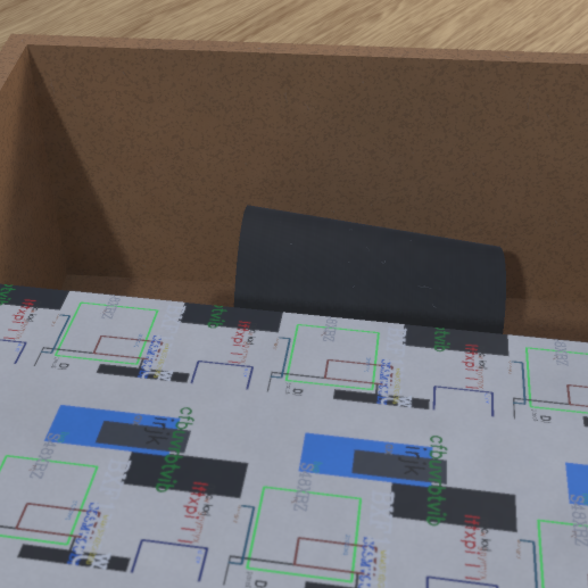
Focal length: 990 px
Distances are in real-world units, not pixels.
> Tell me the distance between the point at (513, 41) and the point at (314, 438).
545 mm
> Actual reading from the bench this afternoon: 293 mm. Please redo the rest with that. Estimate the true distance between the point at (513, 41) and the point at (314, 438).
293 mm
